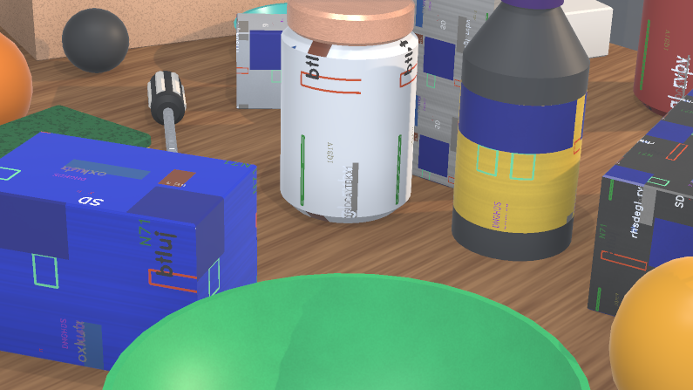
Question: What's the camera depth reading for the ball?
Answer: 790 mm

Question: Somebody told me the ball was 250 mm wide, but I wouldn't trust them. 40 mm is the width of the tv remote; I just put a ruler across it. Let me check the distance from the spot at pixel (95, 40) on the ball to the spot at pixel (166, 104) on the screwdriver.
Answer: 90 mm

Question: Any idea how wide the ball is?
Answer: 39 mm

